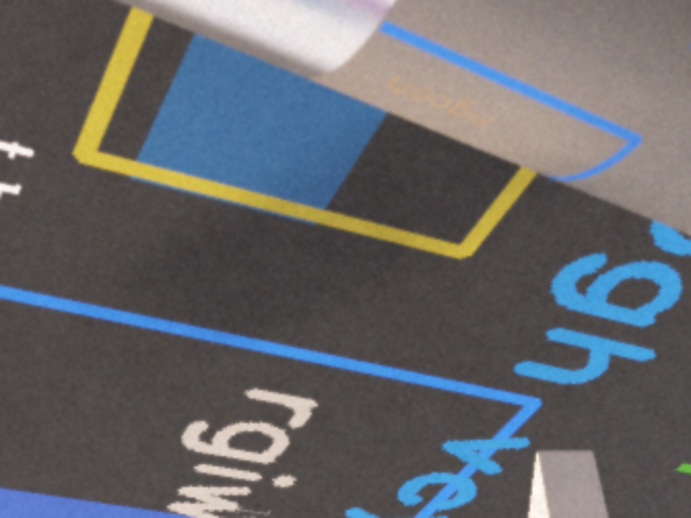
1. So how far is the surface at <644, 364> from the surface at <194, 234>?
From the surface at <644, 364> to the surface at <194, 234> it is 5.7 cm.
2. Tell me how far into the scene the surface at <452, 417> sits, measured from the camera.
The distance between the lens and the surface at <452, 417> is 14.2 cm.
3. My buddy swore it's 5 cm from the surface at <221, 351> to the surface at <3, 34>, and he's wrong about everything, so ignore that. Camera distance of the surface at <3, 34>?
Measured from the camera, the surface at <3, 34> is 9.3 cm away.
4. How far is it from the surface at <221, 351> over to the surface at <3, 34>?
In the real scene, the surface at <221, 351> and the surface at <3, 34> are separated by 4.7 cm, point to point.
